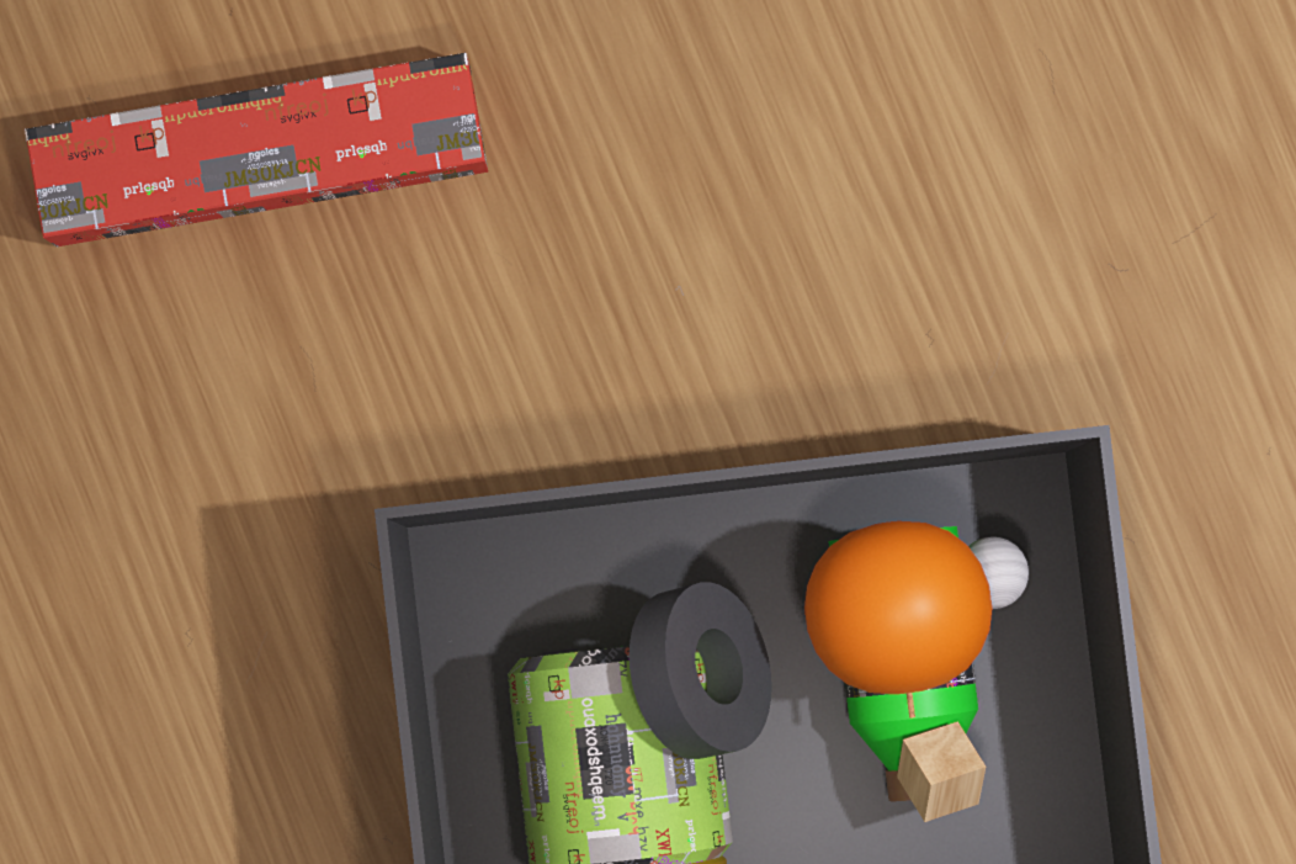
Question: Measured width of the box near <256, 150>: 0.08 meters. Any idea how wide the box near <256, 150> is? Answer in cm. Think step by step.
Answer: Physical size ≈ 8.0 cm, as given
No estimate is needed, so the answer is 8.0 cm.
